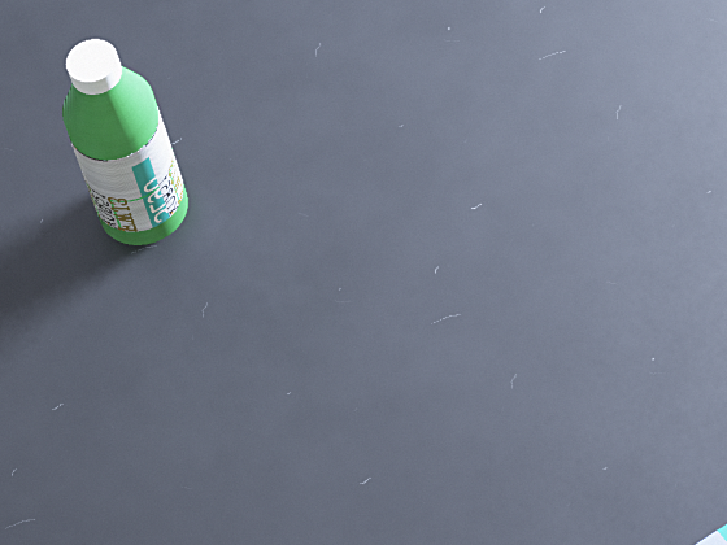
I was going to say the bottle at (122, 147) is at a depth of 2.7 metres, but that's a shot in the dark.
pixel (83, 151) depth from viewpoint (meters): 2.6
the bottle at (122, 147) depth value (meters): 2.6
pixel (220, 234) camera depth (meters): 2.7
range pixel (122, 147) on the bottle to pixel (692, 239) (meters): 0.3
